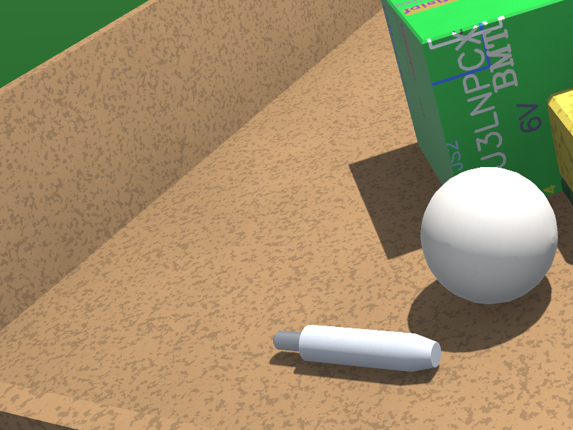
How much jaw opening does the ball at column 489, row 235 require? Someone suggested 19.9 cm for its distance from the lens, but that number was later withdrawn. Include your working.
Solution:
Distance: about 26.6 cm
Edge pixels: (422, 244), (556, 225)
Span in the image = sqrt((556 - 422)^2 + (244 - 225)^2) = 135 px
Focal length: about 940 px
Actual span = distance * span in the image / focal length = 26.6 * 135 / 940 = 3.8 cm
